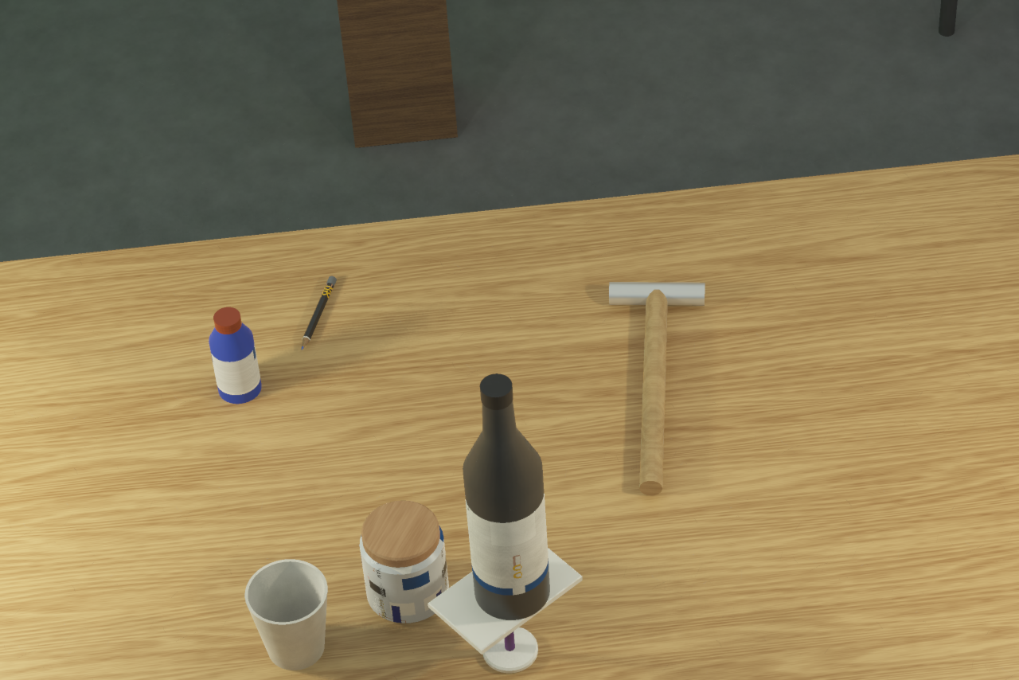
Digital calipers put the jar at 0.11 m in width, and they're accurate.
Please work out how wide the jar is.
0.11 m
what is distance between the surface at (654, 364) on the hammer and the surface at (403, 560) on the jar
around 0.57 m
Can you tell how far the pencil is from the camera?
around 3.92 m
